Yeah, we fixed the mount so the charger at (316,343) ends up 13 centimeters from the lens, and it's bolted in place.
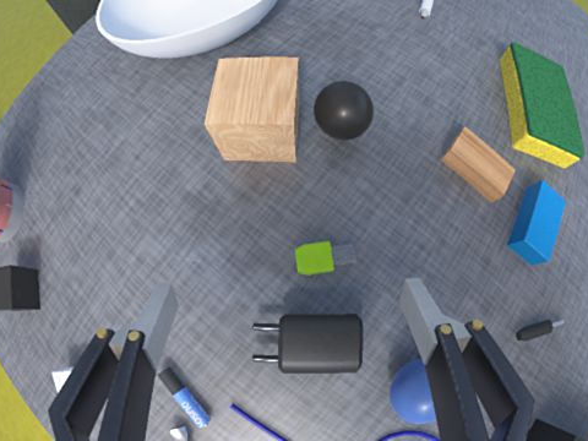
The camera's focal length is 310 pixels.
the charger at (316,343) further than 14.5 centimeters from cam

no

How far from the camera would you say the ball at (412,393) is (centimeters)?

11.4 centimeters

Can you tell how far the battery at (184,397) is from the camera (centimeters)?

13.5 centimeters

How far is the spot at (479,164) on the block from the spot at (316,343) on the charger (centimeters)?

13 centimeters

